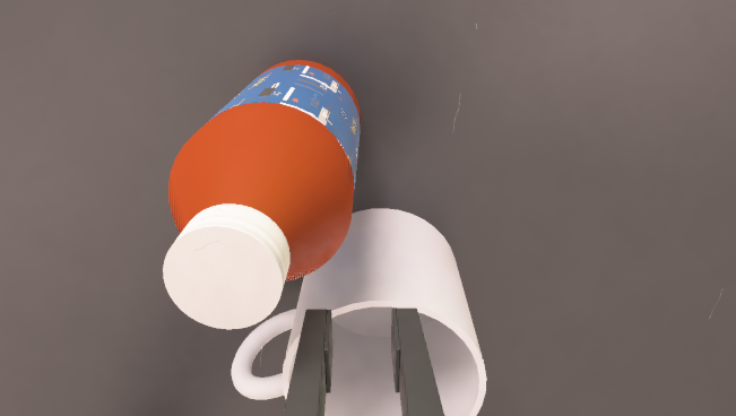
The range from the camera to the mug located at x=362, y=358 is 0.3 meters.
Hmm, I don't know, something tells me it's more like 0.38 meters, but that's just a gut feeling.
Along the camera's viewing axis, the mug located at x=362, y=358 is 0.3 meters out.
